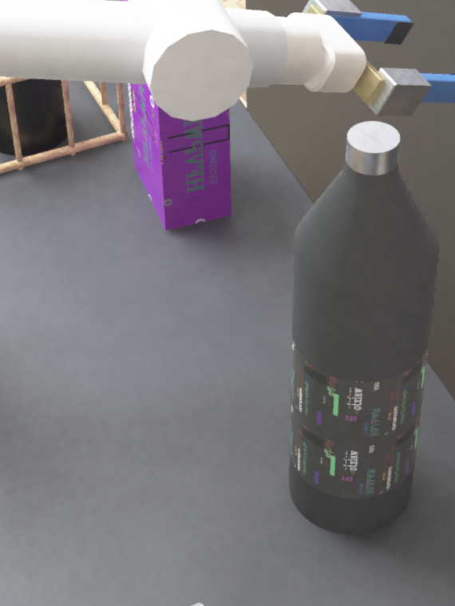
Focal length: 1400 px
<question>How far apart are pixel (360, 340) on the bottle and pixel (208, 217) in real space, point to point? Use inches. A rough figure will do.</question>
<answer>16 in</answer>
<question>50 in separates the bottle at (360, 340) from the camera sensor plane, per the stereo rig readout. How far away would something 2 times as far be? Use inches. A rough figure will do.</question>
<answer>100 in</answer>
